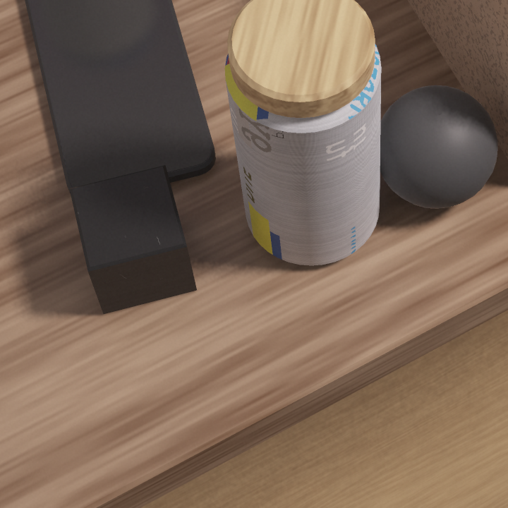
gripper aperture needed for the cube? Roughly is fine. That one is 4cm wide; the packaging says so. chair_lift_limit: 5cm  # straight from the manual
4cm
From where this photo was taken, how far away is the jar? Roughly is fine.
53cm
